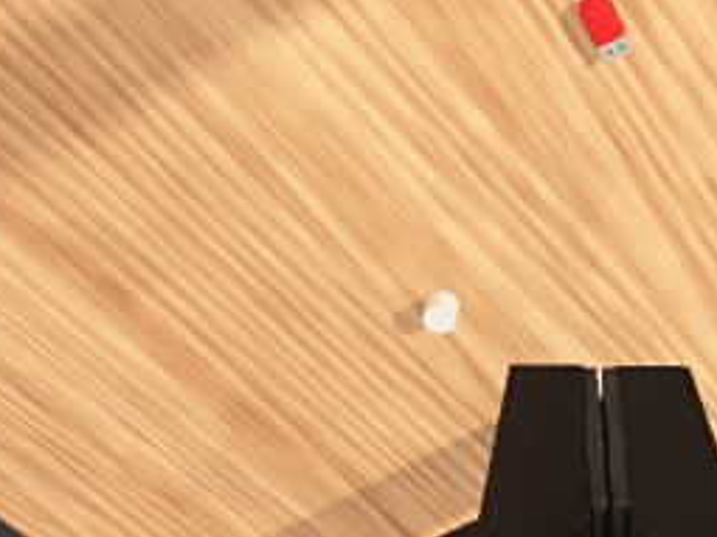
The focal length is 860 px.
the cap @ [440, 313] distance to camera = 467 mm
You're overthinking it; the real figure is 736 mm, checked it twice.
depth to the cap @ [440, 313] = 736 mm
